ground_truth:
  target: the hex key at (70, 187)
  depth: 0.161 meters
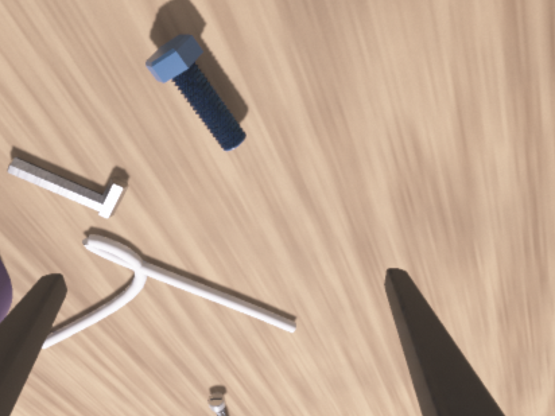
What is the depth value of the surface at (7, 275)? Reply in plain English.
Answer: 0.189 meters.
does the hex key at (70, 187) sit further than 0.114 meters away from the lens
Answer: yes
